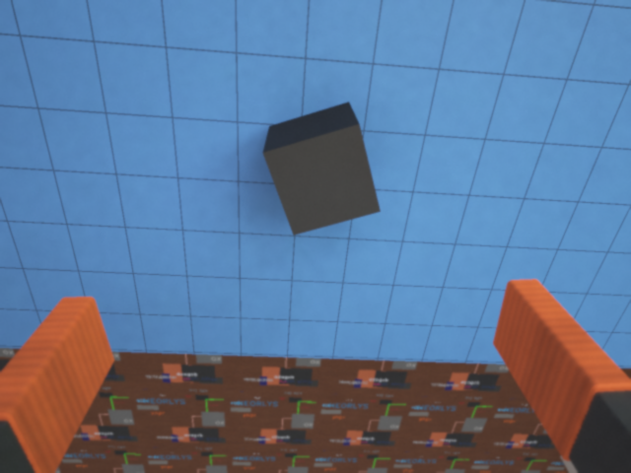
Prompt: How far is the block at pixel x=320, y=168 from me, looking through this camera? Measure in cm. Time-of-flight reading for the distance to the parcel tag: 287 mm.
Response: The depth is 16.2 cm.

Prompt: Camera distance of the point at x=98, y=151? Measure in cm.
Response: Its depth is about 19.4 cm.

